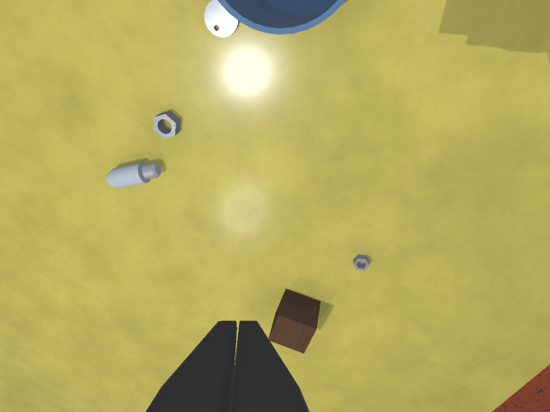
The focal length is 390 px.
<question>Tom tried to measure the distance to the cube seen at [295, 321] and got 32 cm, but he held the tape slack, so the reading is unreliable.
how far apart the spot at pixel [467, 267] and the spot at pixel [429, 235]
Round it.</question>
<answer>Approx. 5 cm</answer>
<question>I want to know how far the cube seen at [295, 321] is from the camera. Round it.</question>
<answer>Approx. 37 cm</answer>
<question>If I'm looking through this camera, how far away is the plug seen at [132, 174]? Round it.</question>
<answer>Approx. 35 cm</answer>
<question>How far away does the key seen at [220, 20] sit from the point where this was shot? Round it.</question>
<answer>Approx. 28 cm</answer>
